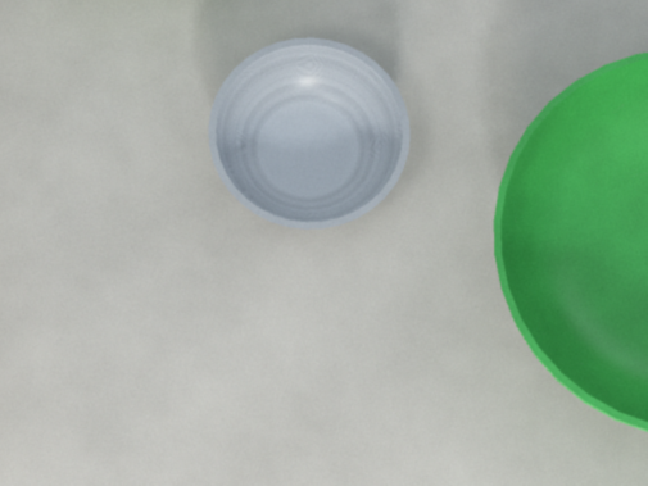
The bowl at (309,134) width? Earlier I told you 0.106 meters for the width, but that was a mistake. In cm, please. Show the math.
Depth ~ 117.7 cm
Opposite edges: (239, 64), (377, 201)
Span in the image = sqrt((377 - 239)**2 + (201 - 64)**2) = 194 px
Focal length ~ 2880 px
Actual span = depth * span in the image / focal length = 117.7 * 194 / 2880 = 7.9 cm
